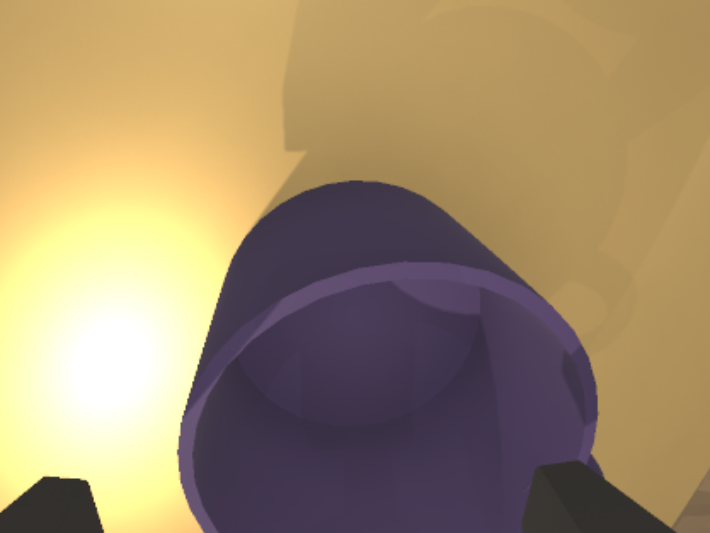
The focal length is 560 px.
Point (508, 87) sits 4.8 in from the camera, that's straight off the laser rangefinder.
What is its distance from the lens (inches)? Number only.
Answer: 4.8
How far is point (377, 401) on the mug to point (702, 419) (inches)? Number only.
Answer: 4.6
